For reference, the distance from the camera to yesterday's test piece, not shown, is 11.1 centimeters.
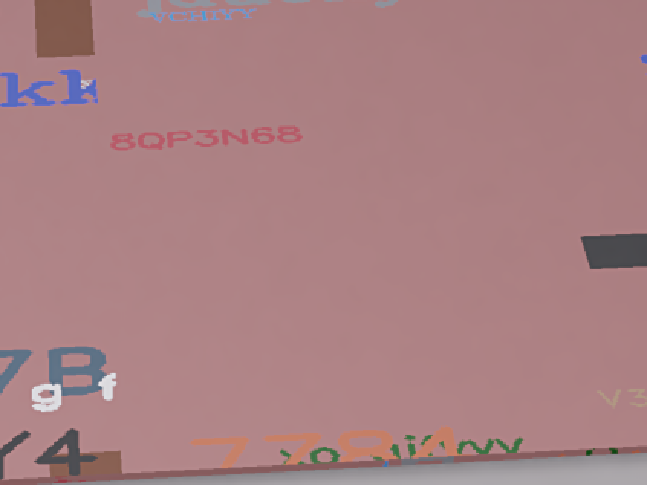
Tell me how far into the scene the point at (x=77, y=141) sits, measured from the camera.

44.6 centimeters

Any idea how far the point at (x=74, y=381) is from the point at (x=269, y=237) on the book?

4.1 centimeters

